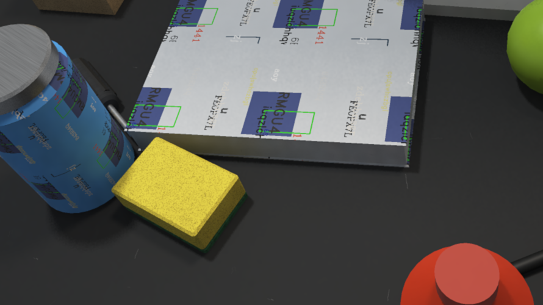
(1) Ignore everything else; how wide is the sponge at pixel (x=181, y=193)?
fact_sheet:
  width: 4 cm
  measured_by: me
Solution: 4 cm
